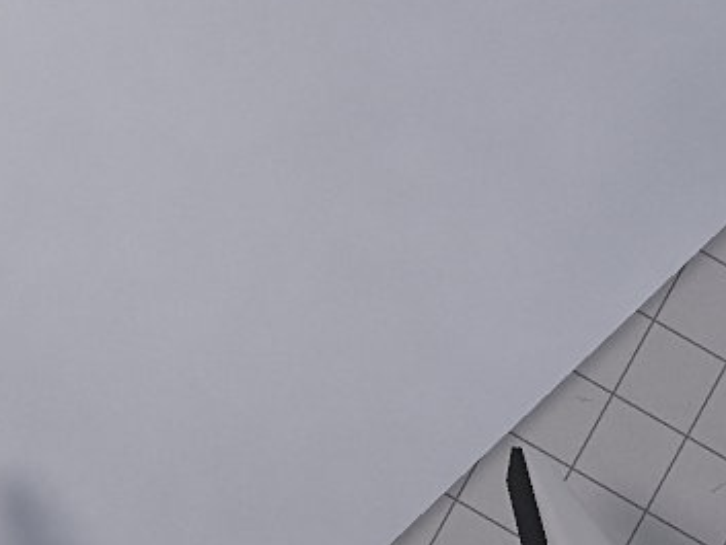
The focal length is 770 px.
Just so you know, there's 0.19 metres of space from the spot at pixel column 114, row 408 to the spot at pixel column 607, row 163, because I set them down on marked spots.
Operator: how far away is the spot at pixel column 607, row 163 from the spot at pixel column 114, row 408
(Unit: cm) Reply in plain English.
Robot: 19 centimetres
